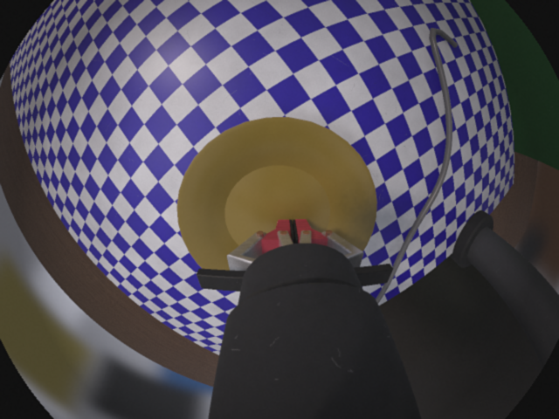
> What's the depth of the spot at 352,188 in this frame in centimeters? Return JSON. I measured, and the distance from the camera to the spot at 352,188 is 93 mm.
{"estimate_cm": 9.3}
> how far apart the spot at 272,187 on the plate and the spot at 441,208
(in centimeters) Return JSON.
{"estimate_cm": 13.3}
